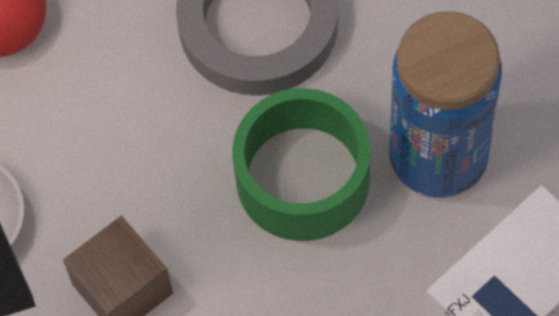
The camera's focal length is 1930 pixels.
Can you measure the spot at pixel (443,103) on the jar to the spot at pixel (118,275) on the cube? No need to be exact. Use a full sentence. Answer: A straight line from the spot at pixel (443,103) on the jar to the spot at pixel (118,275) on the cube would be 24 centimetres long.
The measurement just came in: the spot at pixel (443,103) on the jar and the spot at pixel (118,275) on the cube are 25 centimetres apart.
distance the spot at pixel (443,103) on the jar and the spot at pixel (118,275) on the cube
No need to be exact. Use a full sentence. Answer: The direct distance between the spot at pixel (443,103) on the jar and the spot at pixel (118,275) on the cube works out to 25 centimetres.
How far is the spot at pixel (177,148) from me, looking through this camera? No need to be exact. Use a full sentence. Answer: The range from the camera to the spot at pixel (177,148) is 139 centimetres.
